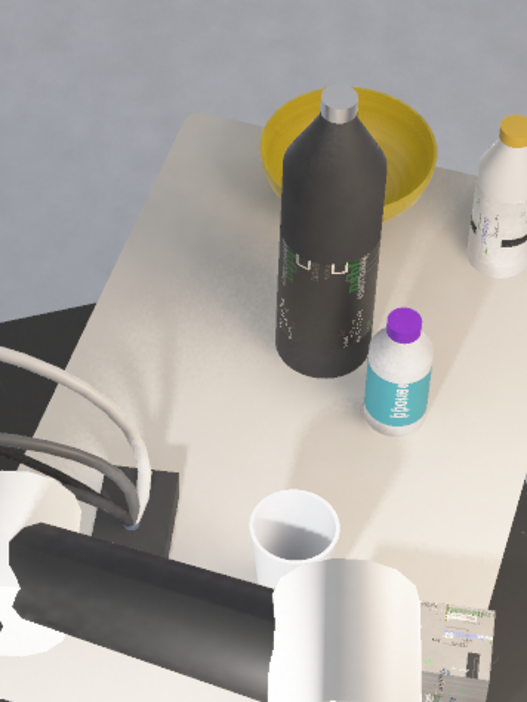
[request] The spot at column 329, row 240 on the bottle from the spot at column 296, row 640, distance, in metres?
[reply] About 0.62 metres.
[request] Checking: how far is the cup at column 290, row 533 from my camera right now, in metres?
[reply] About 1.82 metres.
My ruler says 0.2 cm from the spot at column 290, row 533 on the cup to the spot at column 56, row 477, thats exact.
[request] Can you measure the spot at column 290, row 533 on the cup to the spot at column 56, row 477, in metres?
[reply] It looks closer to 0.2 metres, so I'd double-check that 0.2 cm.
